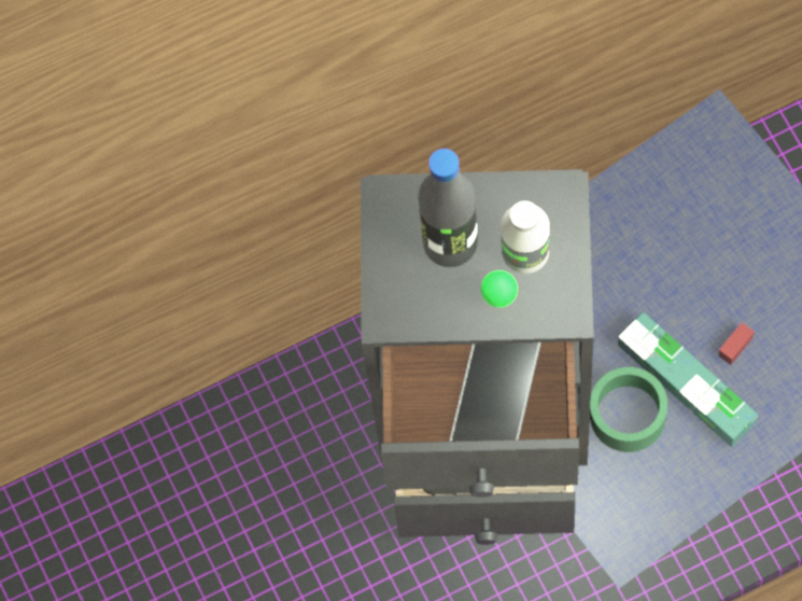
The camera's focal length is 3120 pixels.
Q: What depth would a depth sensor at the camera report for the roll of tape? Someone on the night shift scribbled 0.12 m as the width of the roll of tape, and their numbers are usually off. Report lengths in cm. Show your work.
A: Physical span ≈ 9.3 cm
Edge pixels: (590, 409), (666, 409)
Span in the image = 666 − 590 = 76 px
Depth = focal length × physical span ÷ span in the image = 3120 × 9.3 ÷ 76 = 381.8 cm
